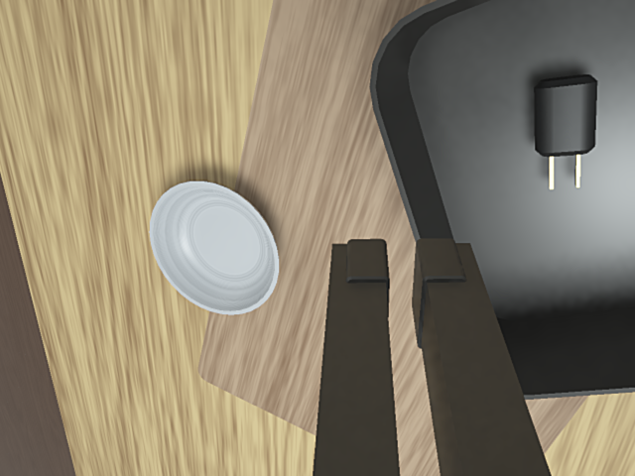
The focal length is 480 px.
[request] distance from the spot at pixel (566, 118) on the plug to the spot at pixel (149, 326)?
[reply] Approx. 35.3 cm
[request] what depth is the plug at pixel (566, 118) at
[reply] Approx. 22.2 cm
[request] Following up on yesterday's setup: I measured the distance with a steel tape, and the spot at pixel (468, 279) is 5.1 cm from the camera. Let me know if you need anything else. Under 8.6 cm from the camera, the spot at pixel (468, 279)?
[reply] Yes
